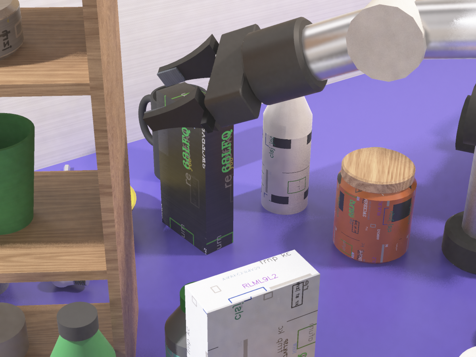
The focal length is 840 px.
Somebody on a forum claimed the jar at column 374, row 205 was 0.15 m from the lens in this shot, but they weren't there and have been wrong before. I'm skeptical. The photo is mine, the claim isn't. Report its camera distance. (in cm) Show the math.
Actual size: about 8.3 cm
Opposite edges: (335, 200), (413, 210)
Size in the image = sqrt((413 - 335)^2 + (210 - 200)^2) = 79 px
Depth = focal length * actual size / size in the image = 840 * 8.3 / 79 = 88.3 cm
